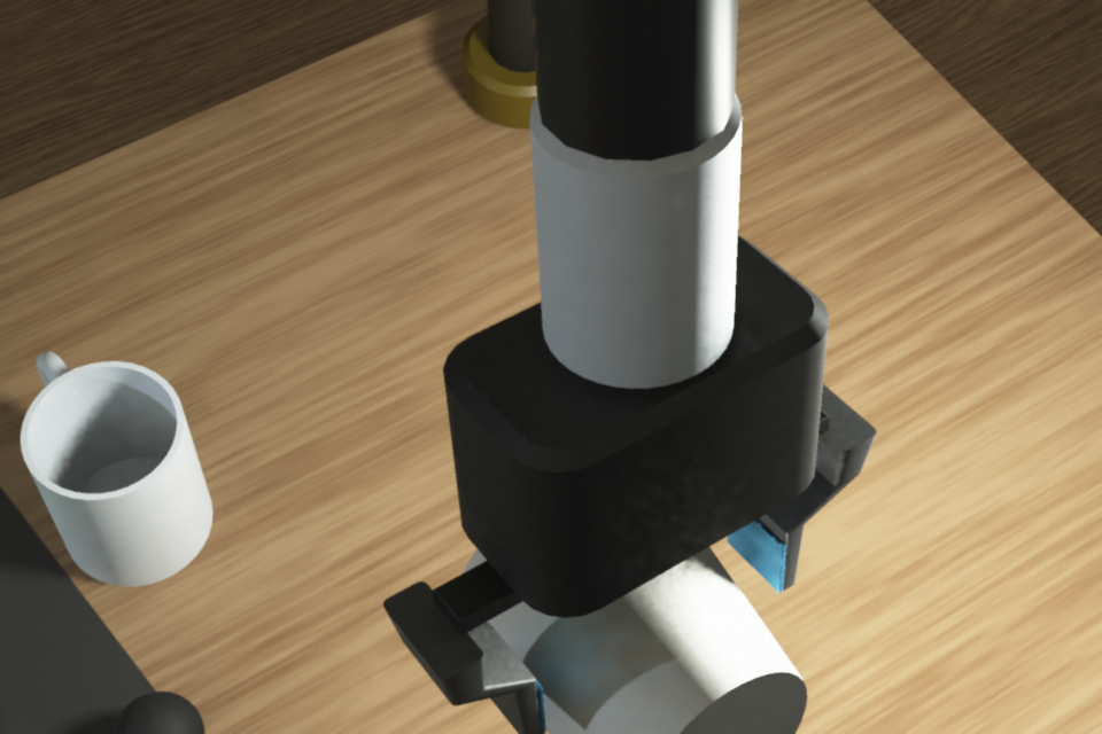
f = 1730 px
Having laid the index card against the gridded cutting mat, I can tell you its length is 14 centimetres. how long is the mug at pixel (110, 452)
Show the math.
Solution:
Depth: about 80.8 cm
Edge pixels: (82, 367), (150, 583)
Span in pixels = sqrt((150 - 82)^2 + (583 - 367)^2) = 226 px
Actual span = depth * span in pixels / focal length = 80.8 * 226 / 1730 = 10.6 cm
